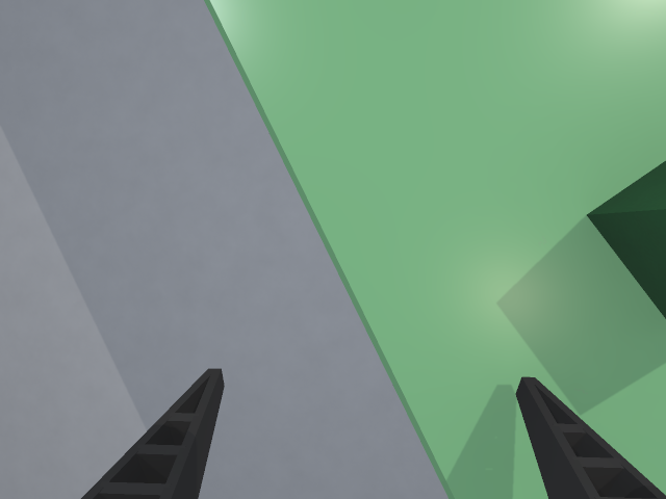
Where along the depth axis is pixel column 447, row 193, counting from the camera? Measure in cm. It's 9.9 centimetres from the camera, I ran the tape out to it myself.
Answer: 9.9 centimetres
